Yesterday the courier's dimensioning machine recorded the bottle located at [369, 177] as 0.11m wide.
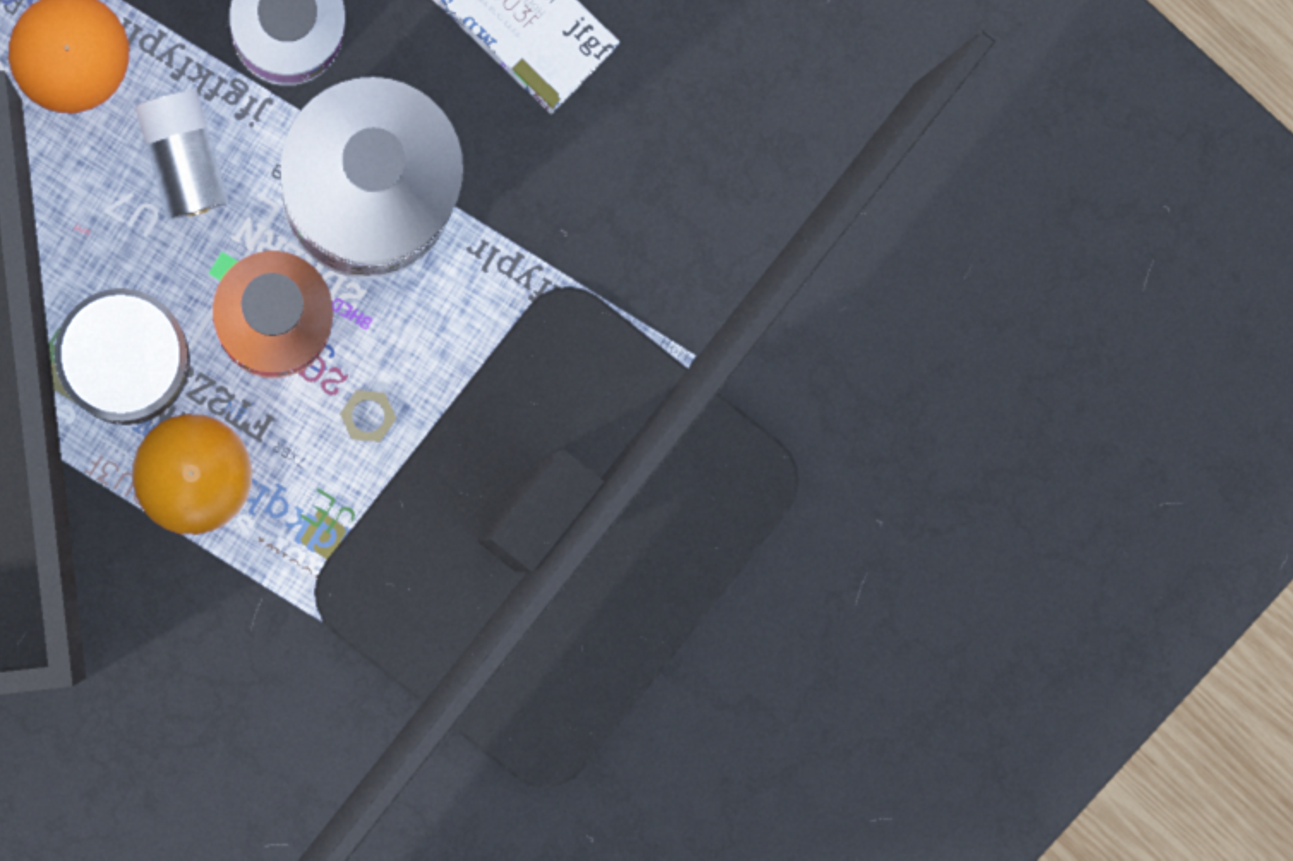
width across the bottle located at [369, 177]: 0.11m
